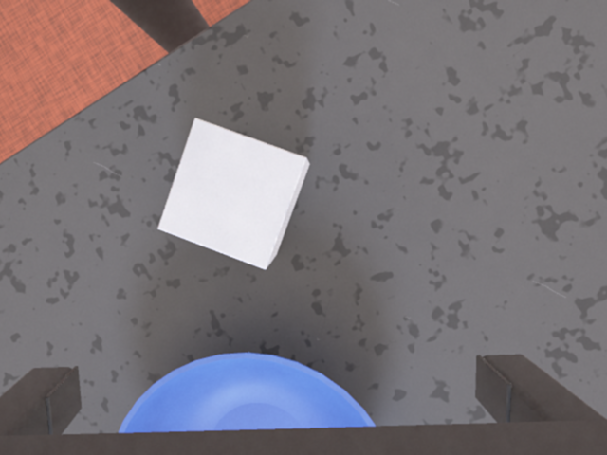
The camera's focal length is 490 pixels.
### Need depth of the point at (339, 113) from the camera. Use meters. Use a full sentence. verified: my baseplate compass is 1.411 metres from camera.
Seen from the camera, the point at (339, 113) lies at a depth of 0.289 metres.

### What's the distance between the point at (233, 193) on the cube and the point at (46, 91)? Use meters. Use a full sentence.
The distance from the point at (233, 193) on the cube to the point at (46, 91) is 1.022 metres.

